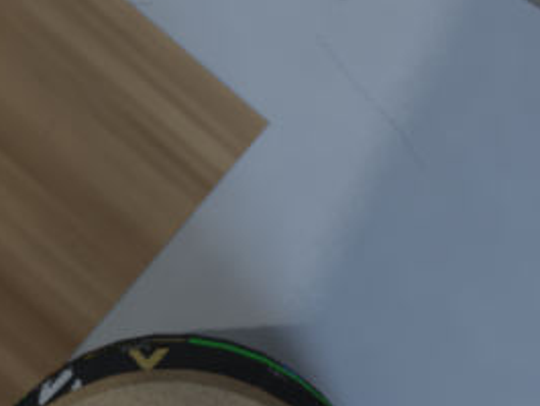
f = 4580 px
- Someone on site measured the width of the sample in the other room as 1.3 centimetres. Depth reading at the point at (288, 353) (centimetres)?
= 95.7
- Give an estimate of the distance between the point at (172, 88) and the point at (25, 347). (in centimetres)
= 6.2
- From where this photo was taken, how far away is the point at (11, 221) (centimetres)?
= 95.6
